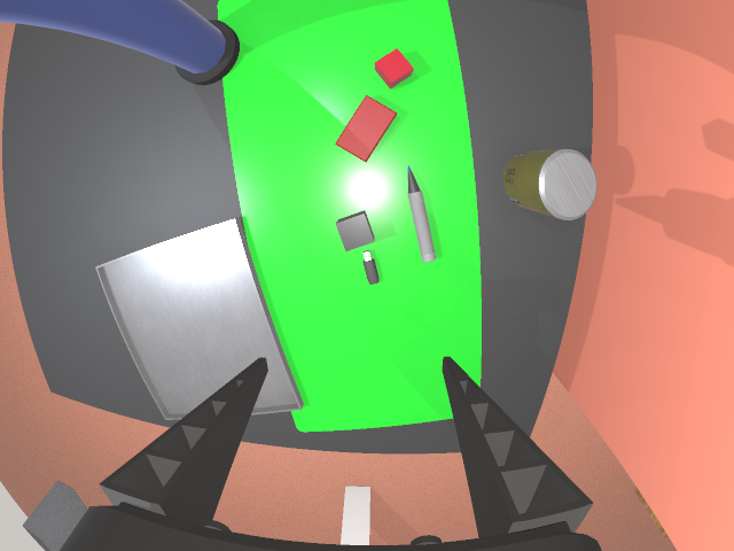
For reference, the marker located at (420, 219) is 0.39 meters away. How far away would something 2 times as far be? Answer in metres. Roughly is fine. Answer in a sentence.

That comes to 0.78 meters.

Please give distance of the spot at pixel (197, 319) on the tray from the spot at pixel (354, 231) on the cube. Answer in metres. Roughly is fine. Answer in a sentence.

It comes to 0.26 meters.

